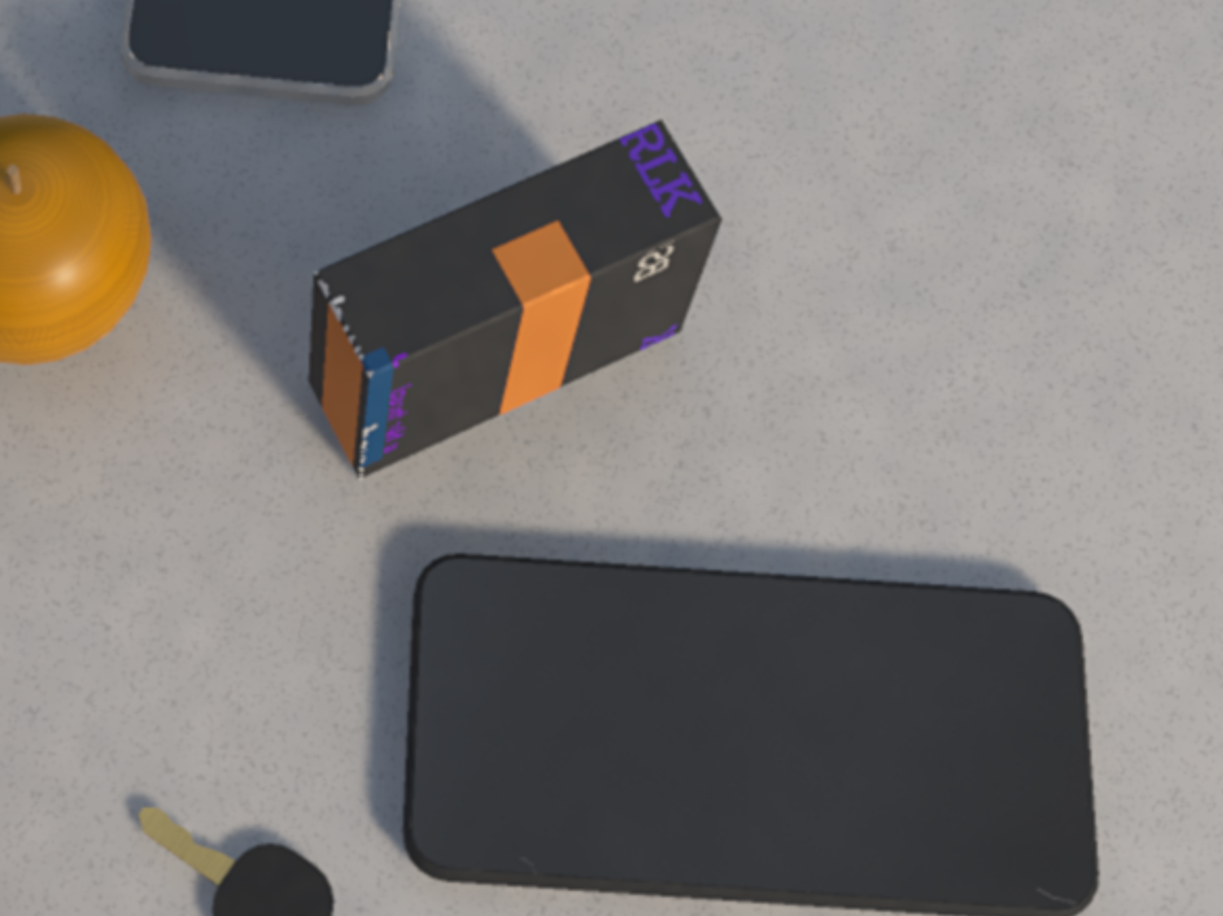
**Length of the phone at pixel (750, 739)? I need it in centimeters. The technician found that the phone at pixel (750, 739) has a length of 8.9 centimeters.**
8.9 centimeters.

